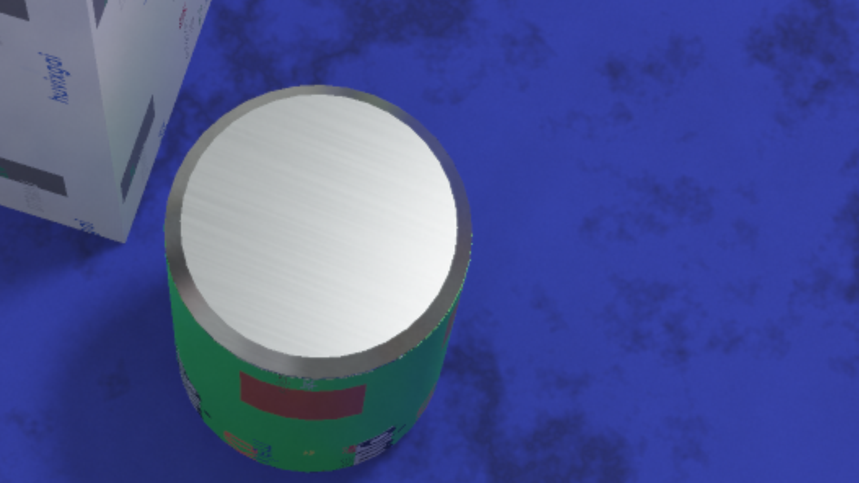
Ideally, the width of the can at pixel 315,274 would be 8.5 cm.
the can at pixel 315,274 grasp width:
7 cm.
